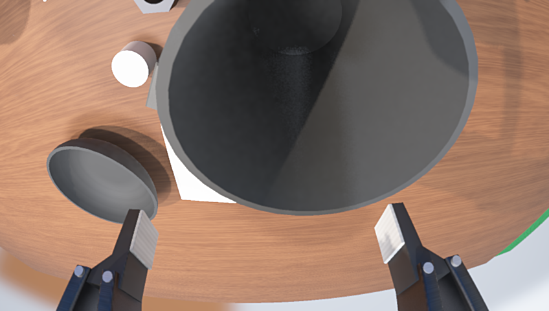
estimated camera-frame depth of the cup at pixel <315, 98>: 12 centimetres
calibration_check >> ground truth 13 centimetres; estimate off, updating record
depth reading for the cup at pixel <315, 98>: 13 centimetres
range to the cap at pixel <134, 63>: 14 centimetres
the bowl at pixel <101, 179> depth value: 25 centimetres
